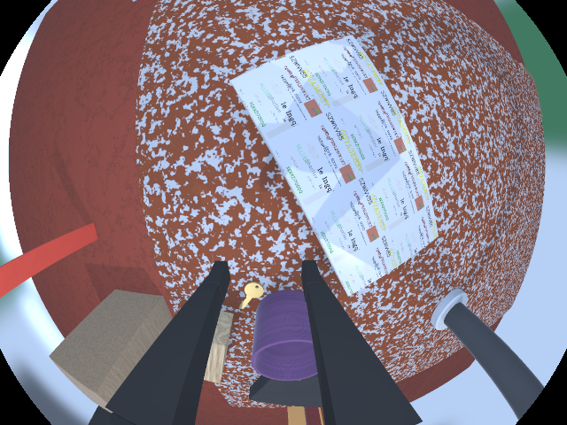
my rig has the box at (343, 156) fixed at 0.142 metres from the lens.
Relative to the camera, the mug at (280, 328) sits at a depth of 0.16 metres.
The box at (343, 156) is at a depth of 0.142 metres.
